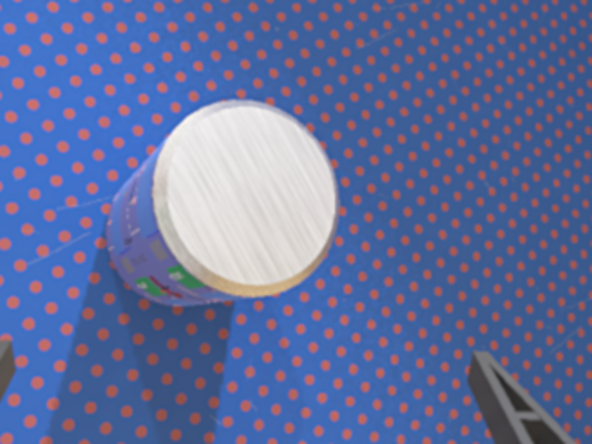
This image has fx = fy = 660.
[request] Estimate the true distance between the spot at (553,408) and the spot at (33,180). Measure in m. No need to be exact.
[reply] 0.34 metres.
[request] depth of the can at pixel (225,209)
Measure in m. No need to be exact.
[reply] 0.23 metres.
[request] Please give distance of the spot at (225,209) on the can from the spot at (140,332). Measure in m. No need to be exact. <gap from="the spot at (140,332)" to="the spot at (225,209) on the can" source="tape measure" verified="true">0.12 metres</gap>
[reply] 0.12 metres.
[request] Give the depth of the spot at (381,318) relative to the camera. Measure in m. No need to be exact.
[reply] 0.39 metres.
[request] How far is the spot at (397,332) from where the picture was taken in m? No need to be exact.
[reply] 0.39 metres.
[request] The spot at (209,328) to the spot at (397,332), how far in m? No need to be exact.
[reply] 0.12 metres.
